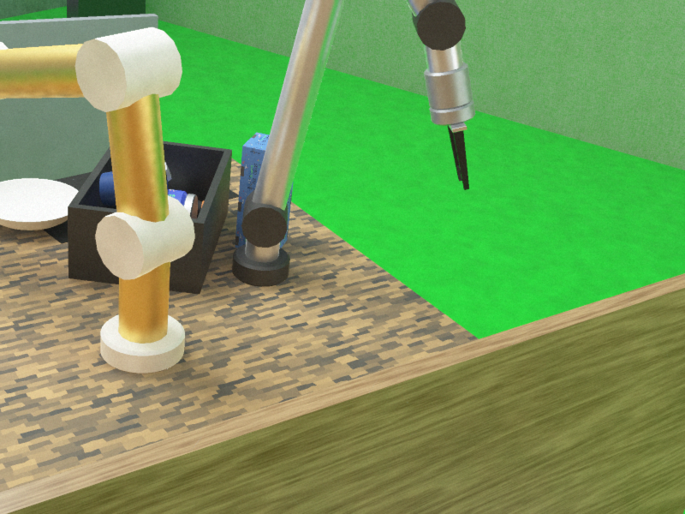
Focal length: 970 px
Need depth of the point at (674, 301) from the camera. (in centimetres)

96.6 cm.

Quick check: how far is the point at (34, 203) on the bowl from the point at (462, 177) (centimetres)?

73.9 cm.

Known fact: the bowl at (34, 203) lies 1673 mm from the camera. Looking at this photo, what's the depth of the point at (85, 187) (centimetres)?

148.8 cm.

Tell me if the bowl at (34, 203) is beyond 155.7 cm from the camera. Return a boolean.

True

